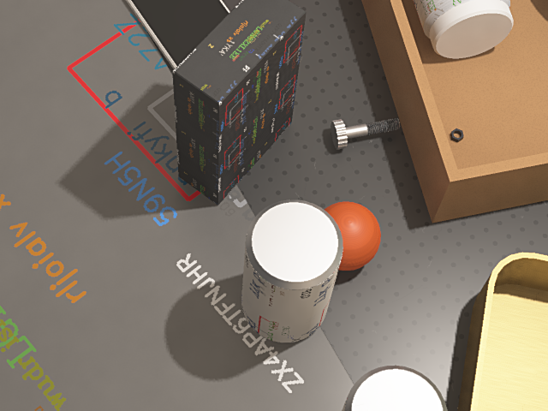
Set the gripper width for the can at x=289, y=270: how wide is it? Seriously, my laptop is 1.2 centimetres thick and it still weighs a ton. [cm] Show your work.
Distance from the camera ≈ 76.7 cm
Edge pixels: (244, 267), (336, 274)
Apparent span = √((336 − 244)² + (274 − 267)²) = 92 px
Focal length ≈ 1130 px
Actual span = distance from the camera × apparent span / focal length = 76.7 × 92 / 1130 = 6.2 cm
